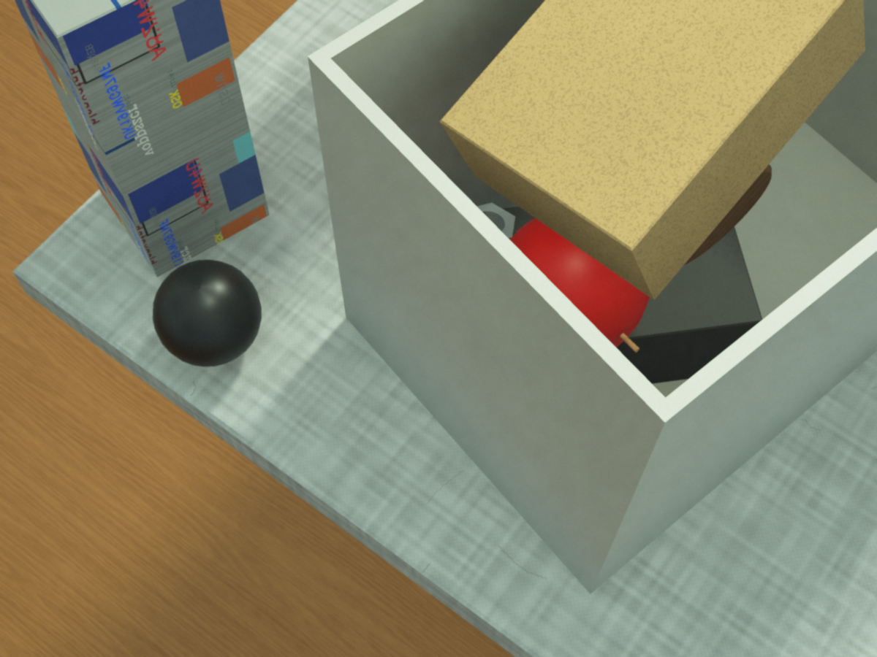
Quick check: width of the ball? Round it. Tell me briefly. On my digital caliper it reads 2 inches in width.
That's given as 2 inches.

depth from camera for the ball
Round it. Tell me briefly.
22 inches.

